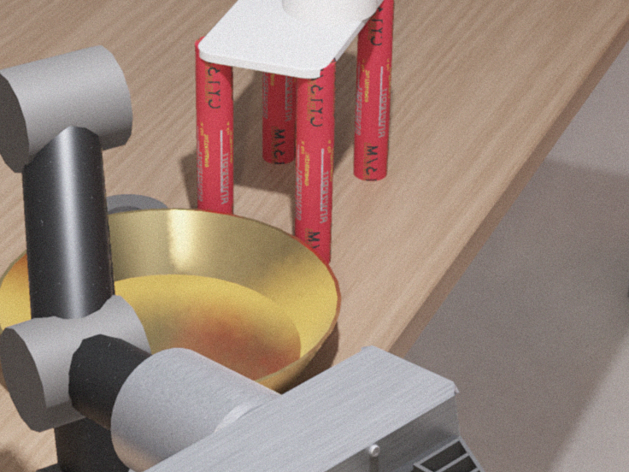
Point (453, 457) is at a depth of 0.863 meters.
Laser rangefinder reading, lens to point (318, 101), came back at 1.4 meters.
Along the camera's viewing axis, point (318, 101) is 1.4 meters out.
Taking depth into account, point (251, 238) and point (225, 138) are 0.074 meters apart.
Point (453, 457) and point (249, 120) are 0.853 meters apart.
